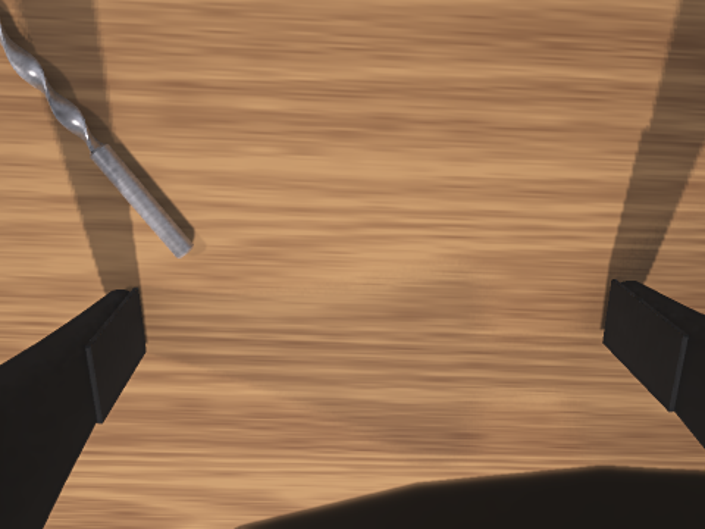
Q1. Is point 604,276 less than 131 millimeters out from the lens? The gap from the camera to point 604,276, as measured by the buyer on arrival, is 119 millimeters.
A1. yes

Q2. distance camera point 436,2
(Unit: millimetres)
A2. 102 millimeters

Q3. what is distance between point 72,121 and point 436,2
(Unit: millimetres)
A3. 65 millimeters

